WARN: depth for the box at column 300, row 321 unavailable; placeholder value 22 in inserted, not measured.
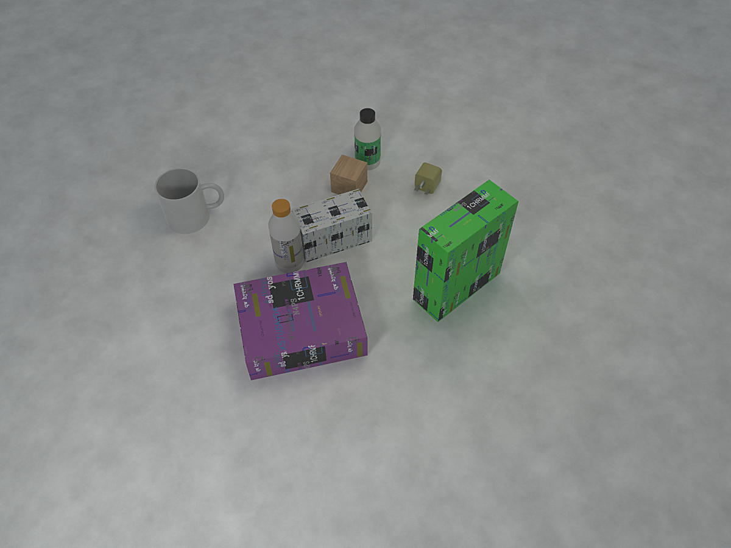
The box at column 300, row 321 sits 43.5 in from the camera.
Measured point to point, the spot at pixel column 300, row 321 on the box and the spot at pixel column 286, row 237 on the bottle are 5.8 in apart.
